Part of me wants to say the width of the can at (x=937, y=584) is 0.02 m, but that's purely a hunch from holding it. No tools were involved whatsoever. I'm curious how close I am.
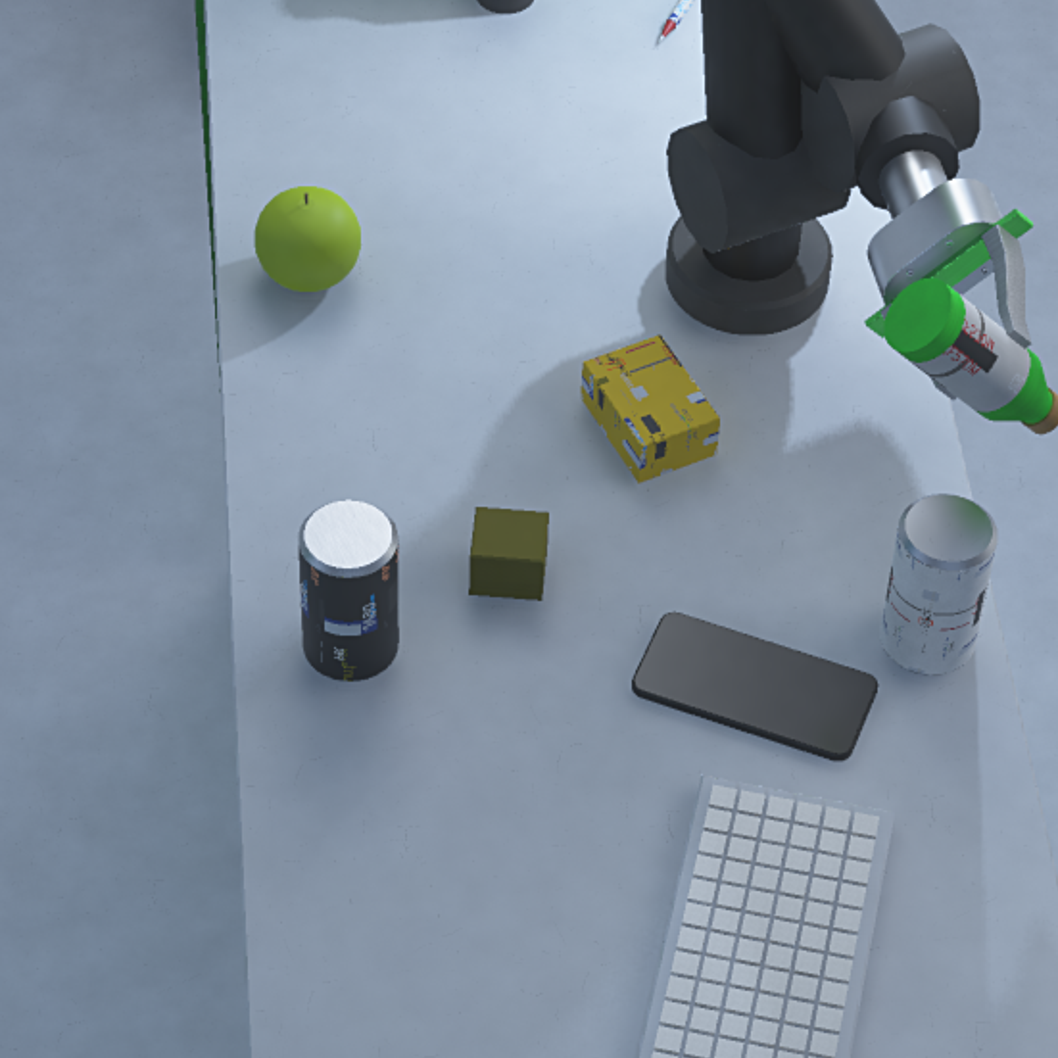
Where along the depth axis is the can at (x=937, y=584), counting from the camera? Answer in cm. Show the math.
Real size ≈ 6.5 cm
Edges: (890, 574), (986, 594)
Size in pixels = √((986 − 890)² + (594 − 574)²) = 98 px
Focal length ≈ 3390 px
Distance = focal length × real size / size in pixels = 3390 × 6.5 / 98 = 224.8 cm
